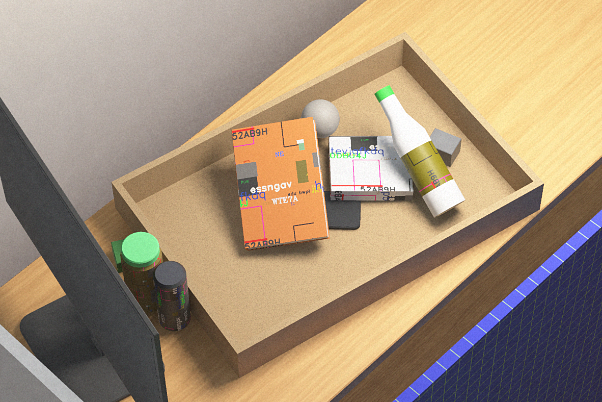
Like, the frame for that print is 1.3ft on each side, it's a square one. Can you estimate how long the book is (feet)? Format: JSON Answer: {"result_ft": 0.7}
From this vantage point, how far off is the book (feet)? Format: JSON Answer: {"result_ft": 9.9}
